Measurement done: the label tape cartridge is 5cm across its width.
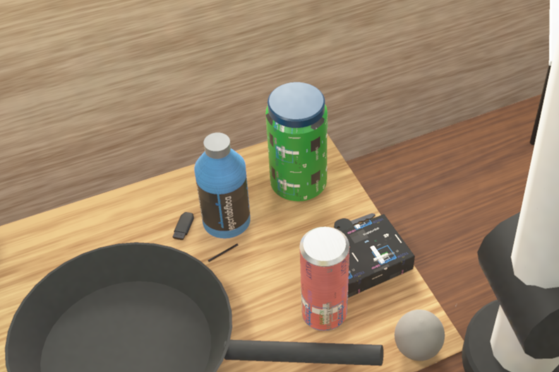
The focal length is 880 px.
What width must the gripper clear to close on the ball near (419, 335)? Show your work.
Depth ≈ 97.1 cm
Opposite edges: (401, 317), (437, 352)
Span in pixels = √((437 − 401)² + (352 − 317)²) = 50 px
Actual span = depth × span in pixels / focal length = 97.1 × 50 / 880 = 5.5 cm
